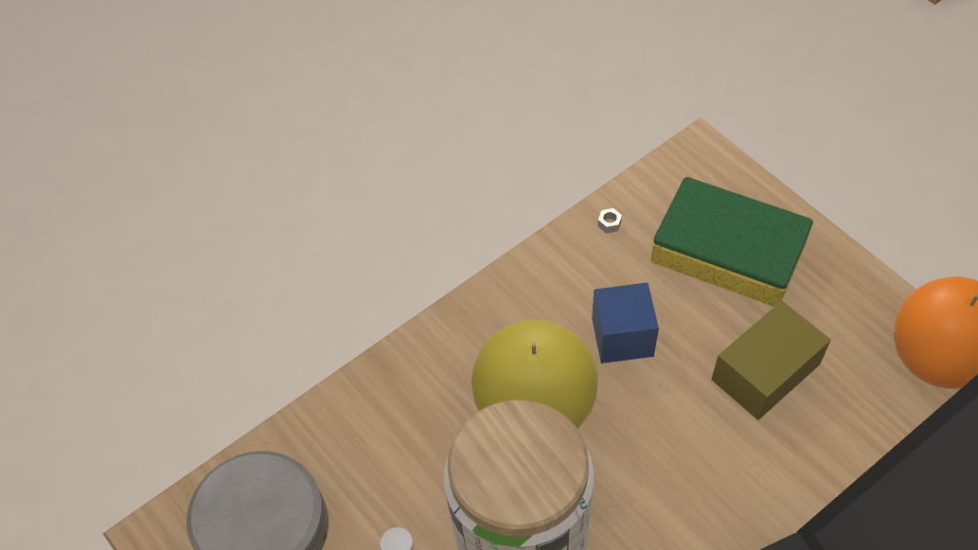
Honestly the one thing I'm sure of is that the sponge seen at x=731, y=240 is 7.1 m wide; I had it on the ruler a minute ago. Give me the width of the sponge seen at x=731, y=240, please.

It looks closer to 7.1 cm, so I'd double-check that 7.1 m.

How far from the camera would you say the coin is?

about 68.7 cm

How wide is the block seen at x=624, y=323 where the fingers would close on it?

about 4.3 cm

